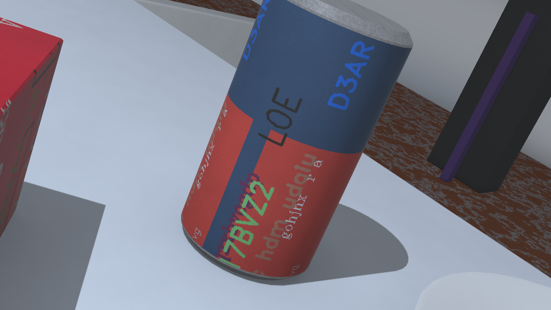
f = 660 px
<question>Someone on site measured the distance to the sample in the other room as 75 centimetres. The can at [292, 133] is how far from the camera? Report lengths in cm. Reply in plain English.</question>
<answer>The distance between the lens and the can at [292, 133] is 26.2 cm.</answer>
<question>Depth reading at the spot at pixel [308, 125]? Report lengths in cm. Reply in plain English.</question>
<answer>In camera coordinates, the spot at pixel [308, 125] has a depth of 26.1 cm.</answer>
